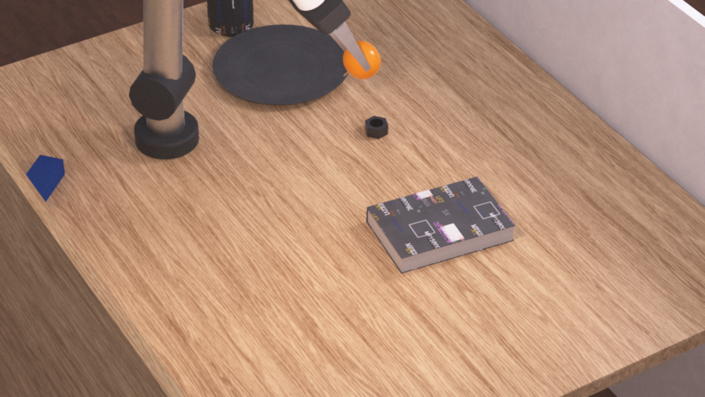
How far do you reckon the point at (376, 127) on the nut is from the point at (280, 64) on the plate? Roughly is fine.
approx. 0.3 m
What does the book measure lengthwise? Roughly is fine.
approx. 0.2 m
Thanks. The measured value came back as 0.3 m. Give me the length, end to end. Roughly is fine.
0.3 m
